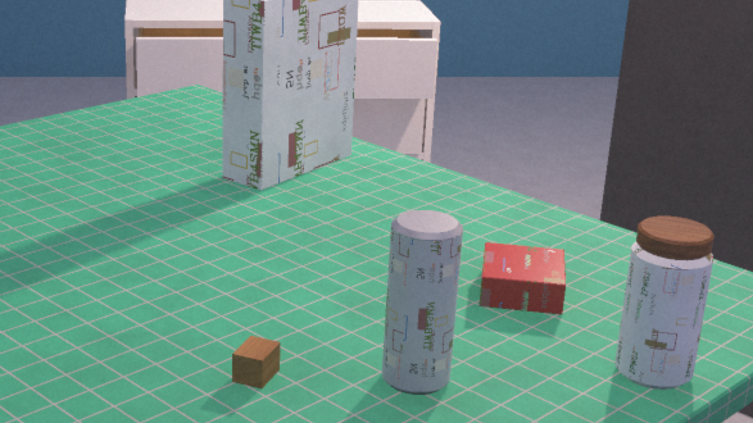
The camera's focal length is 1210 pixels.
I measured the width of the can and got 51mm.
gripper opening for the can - 51mm
